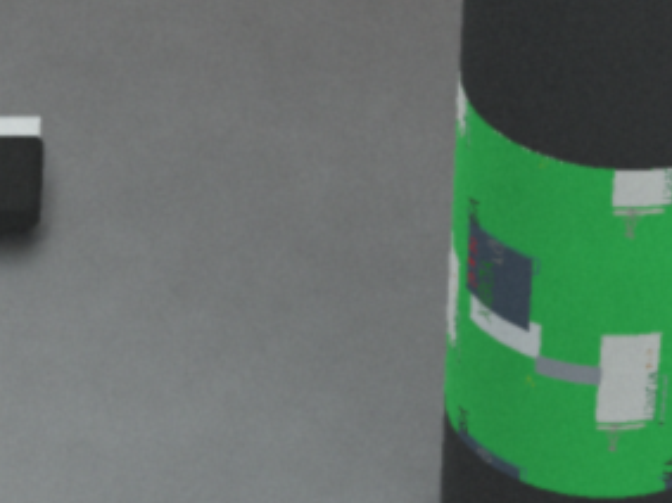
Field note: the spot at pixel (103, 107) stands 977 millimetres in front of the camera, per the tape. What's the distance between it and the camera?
The spot at pixel (103, 107) has a depth from the camera of 977 millimetres.
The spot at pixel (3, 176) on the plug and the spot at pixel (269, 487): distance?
A string stretched from the spot at pixel (3, 176) on the plug to the spot at pixel (269, 487) would measure 126 millimetres.
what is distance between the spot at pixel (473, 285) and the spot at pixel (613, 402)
A string stretched from the spot at pixel (473, 285) to the spot at pixel (613, 402) would measure 39 millimetres.
